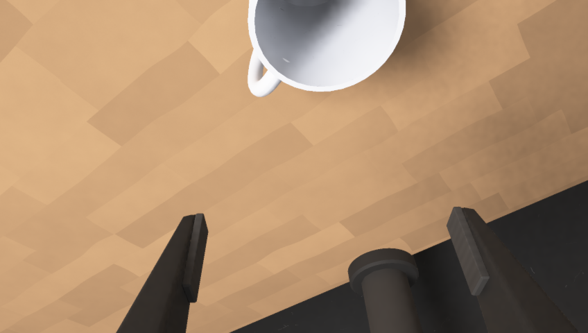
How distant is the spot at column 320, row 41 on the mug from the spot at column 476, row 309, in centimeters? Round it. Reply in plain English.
The distance from the spot at column 320, row 41 on the mug to the spot at column 476, row 309 is 49 centimetres.

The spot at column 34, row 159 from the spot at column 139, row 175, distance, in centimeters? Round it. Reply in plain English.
Measured in 3D, the distance from the spot at column 34, row 159 to the spot at column 139, row 175 is 10 centimetres.

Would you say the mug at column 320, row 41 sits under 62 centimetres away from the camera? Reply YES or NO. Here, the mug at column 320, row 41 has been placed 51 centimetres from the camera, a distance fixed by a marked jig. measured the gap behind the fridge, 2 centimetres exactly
YES

